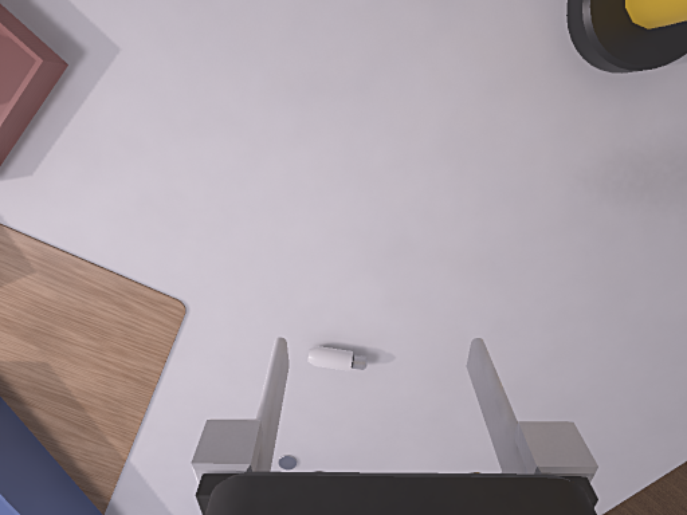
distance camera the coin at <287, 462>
In camera coordinates, the coin at <287, 462> has a depth of 40.4 cm.
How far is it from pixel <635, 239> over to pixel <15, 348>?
A straight line from pixel <635, 239> to pixel <15, 348> would be 54.5 cm long.
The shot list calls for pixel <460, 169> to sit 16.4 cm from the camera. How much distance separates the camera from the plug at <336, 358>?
Seen from the camera, the plug at <336, 358> lies at a depth of 34.4 cm.
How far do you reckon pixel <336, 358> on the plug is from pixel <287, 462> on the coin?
As the crow flies, pixel <336, 358> on the plug to pixel <287, 462> on the coin is 14.5 cm.
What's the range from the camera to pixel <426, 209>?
Pixel <426, 209> sits 31.2 cm from the camera.
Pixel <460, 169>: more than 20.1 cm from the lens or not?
Yes
